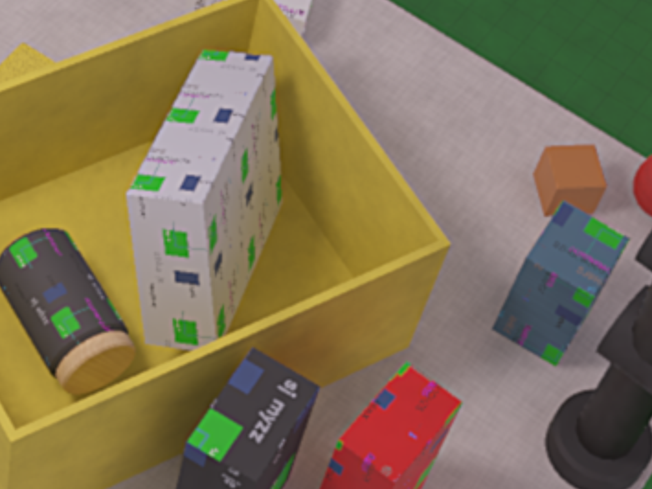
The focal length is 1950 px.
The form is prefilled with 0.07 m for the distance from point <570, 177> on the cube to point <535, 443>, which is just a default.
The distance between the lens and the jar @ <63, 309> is 1.61 m.
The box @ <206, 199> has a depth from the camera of 1.52 m.
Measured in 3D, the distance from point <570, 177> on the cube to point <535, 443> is 0.26 m.
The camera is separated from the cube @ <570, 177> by 1.81 m.
